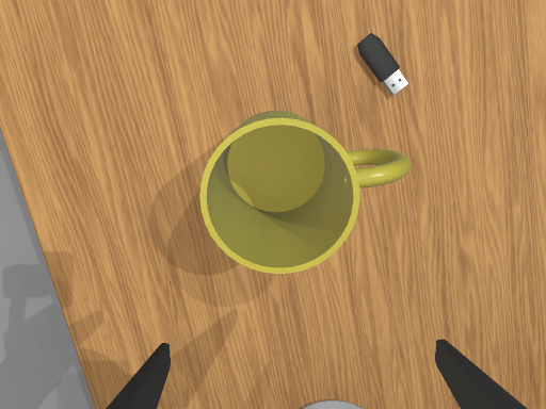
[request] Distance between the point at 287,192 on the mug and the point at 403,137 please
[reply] 8.9 cm or so.
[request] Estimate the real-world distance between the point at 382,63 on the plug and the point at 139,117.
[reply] I get 16.5 cm.
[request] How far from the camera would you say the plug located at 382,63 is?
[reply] I'd estimate 28.6 cm.
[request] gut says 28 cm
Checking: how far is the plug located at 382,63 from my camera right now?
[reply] Roughly 28.6 cm from the viewpoint.
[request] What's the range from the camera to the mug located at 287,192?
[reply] It's 31.1 cm away.
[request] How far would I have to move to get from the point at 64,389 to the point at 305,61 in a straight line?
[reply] roughly 84 cm
